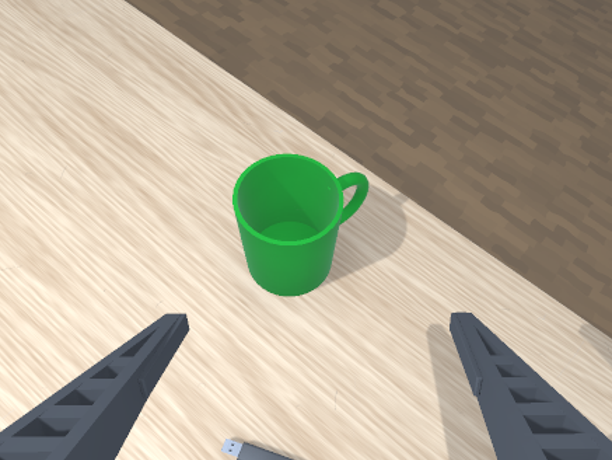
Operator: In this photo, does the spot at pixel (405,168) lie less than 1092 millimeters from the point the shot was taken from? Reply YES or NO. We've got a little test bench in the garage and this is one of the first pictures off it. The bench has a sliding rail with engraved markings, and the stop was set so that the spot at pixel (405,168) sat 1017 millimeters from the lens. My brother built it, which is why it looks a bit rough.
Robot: YES
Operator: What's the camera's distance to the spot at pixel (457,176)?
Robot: Around 1012 millimeters
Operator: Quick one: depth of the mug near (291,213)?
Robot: Around 294 millimeters
